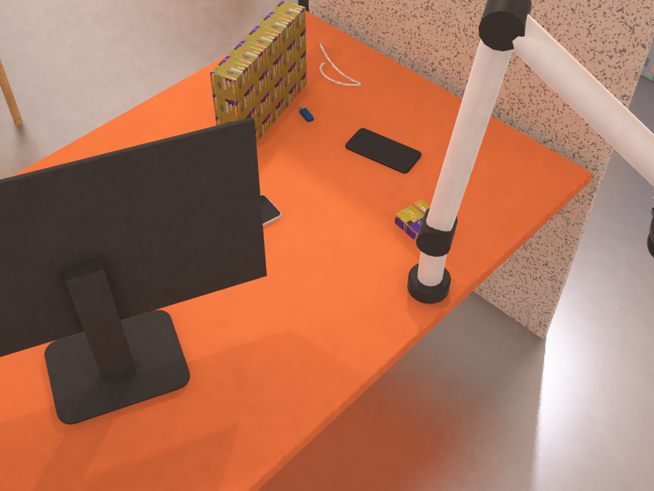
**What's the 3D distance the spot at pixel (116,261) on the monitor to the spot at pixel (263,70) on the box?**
~0.63 m

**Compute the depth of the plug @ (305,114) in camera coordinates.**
~1.81 m

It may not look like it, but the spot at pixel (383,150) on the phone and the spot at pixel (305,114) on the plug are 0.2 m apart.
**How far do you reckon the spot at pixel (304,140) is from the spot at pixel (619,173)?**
~1.28 m

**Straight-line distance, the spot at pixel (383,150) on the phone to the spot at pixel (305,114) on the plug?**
0.2 m

